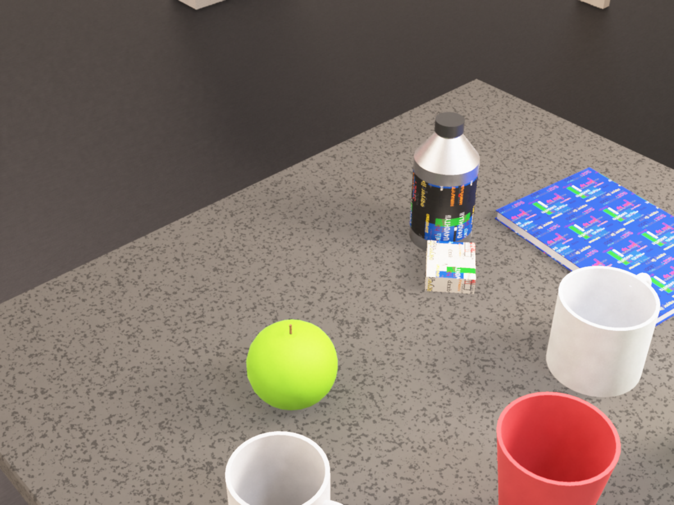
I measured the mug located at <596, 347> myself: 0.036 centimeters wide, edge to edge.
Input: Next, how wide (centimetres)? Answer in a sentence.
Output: I think there's been a mix-up: it looks like 8.5 centimeters, not 0.036 centimeters.
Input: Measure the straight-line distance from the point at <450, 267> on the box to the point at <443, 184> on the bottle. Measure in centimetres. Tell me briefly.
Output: Estimated: 8.5 centimeters.
